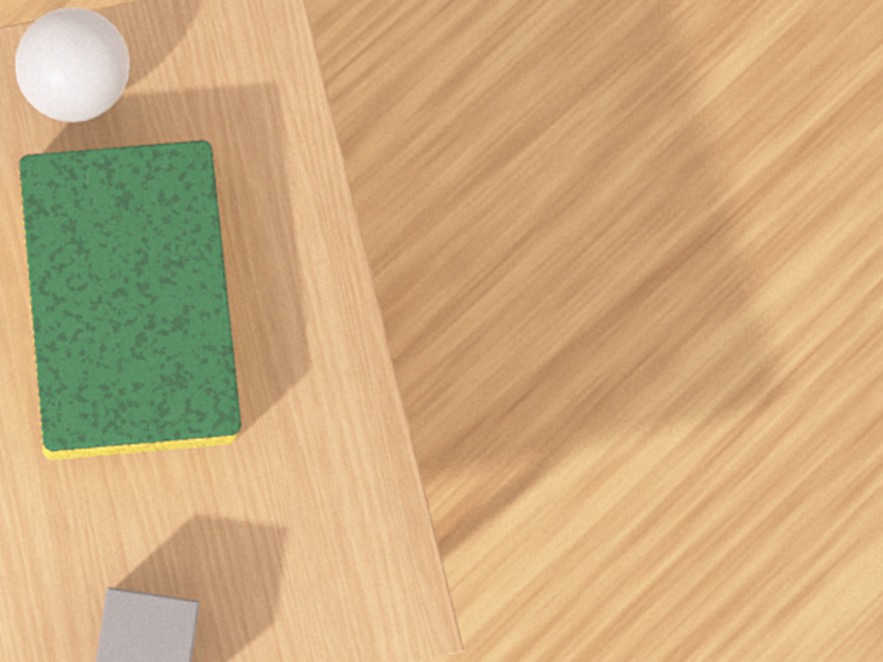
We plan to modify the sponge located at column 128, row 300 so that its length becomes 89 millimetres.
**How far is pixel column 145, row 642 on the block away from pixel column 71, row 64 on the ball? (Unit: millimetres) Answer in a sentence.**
Pixel column 145, row 642 on the block and pixel column 71, row 64 on the ball are 210 millimetres apart.

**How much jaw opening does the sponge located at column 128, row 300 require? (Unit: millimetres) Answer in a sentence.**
Width-wise, the sponge located at column 128, row 300 comes in at 71 millimetres.

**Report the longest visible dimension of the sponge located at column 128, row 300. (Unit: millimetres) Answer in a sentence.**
The longest visible dimension of the sponge located at column 128, row 300 is 113 millimetres.

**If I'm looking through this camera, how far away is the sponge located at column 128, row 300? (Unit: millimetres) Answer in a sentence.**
The distance between the lens and the sponge located at column 128, row 300 is 872 millimetres.

